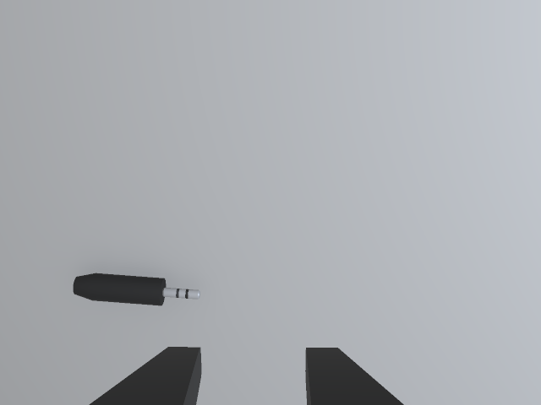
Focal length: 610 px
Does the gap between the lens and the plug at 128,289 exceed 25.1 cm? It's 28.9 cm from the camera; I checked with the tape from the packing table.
Yes
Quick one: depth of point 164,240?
29.5 cm
